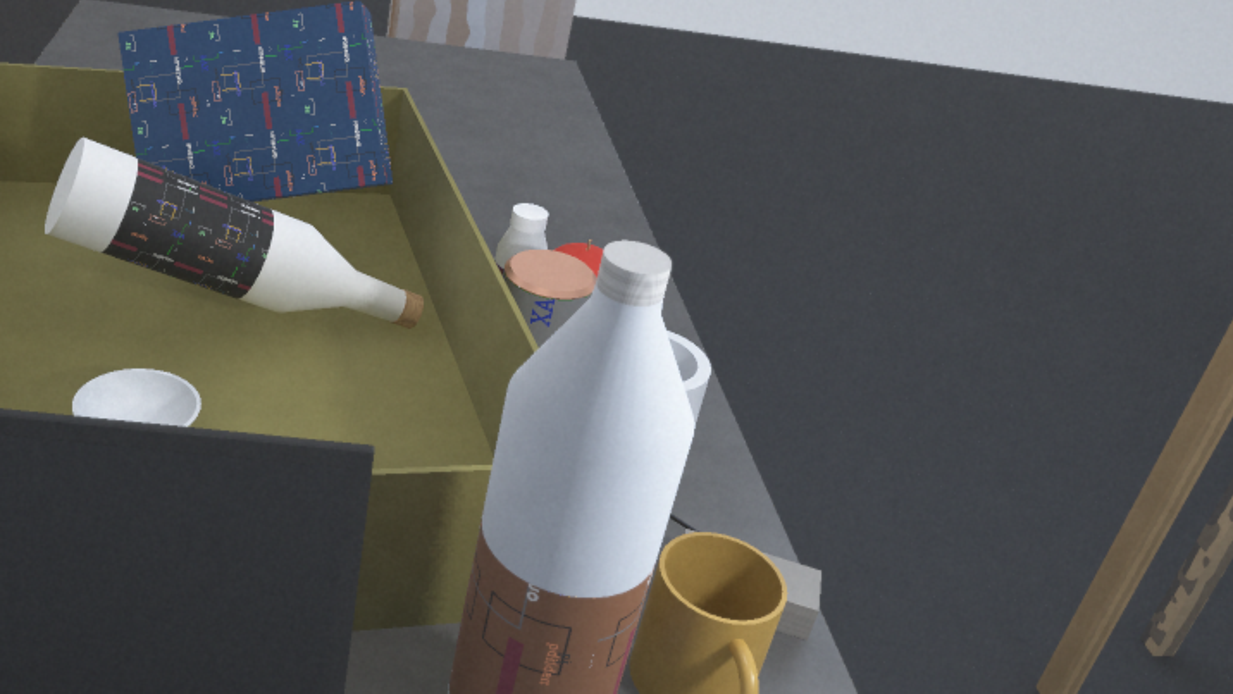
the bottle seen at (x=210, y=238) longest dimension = 12 inches.
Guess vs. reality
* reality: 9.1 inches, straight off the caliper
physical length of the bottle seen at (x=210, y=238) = 9.1 inches.
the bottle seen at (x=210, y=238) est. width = 2.2 inches.
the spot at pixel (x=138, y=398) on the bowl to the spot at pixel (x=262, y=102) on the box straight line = 8.2 inches.
